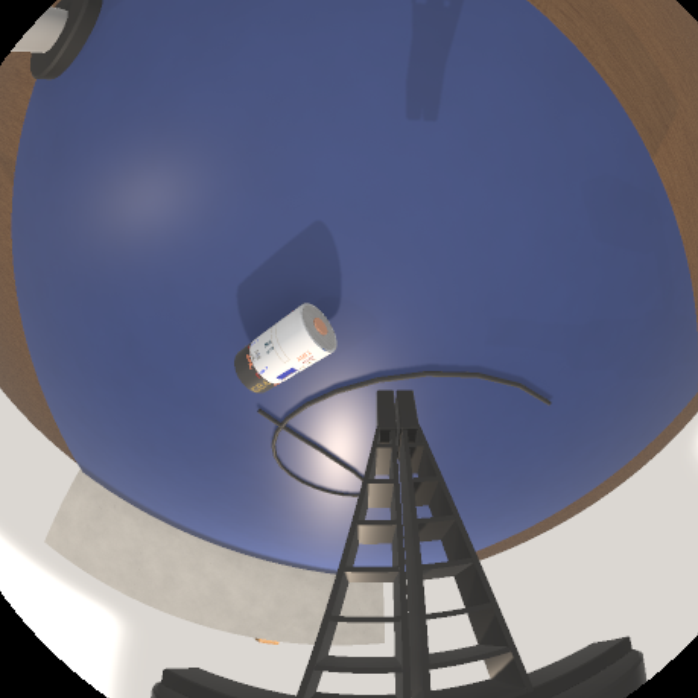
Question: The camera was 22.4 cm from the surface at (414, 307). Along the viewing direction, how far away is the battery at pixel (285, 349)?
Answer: 20.2 cm

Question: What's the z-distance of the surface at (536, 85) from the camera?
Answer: 10.6 cm

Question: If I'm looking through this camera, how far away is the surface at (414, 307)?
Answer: 22.4 cm

